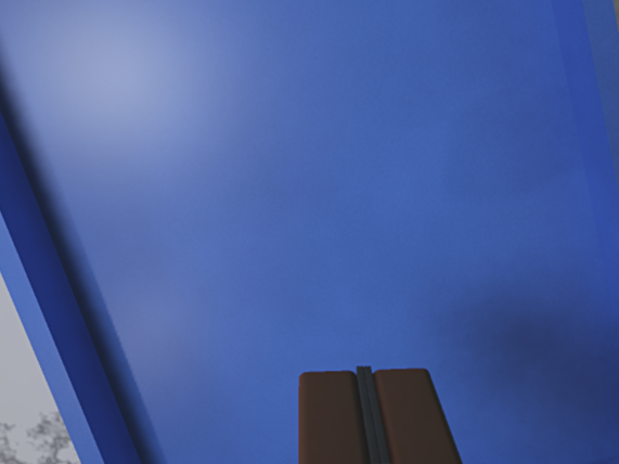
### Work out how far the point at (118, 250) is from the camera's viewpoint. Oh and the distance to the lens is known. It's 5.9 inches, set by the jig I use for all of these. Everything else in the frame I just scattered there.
5.9 inches

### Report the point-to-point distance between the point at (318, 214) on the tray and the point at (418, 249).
1.1 inches

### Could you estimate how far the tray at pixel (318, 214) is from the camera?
5.7 inches

